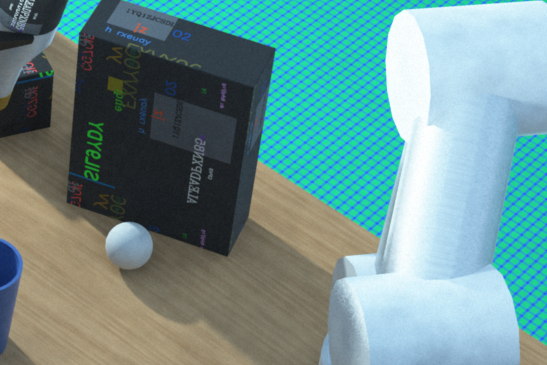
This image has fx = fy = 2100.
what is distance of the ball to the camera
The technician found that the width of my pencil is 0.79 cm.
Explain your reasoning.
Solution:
Real size ≈ 4.2 cm
Endpoints: (105, 245), (152, 245)
Size in pixels = 152 - 105 = 47 px
Depth = focal length × real size / size in pixels = 2100 × 4.2 / 47 = 187.7 cm
